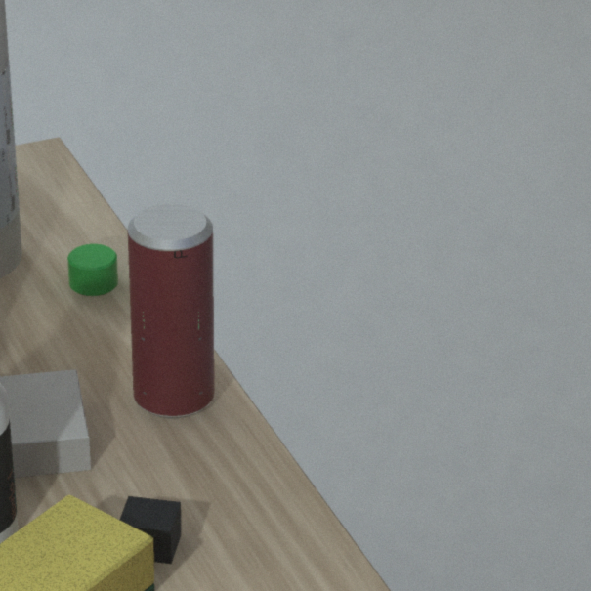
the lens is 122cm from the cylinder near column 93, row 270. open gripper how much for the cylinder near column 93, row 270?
3cm wide.
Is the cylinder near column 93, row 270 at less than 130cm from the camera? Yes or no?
yes
